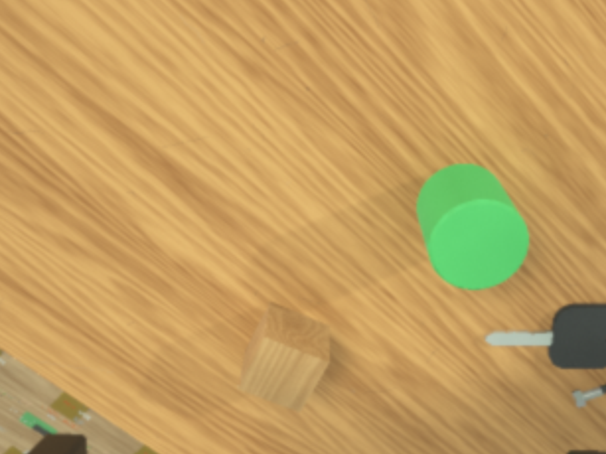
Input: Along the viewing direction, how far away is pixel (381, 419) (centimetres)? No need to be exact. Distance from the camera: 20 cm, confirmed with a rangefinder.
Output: That's given as 20 cm.
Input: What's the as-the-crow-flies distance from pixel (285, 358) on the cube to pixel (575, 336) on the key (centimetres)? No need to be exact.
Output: Straight line: 8 cm.
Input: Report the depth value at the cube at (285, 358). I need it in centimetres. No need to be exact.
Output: The camera is 17 cm from the cube at (285, 358).
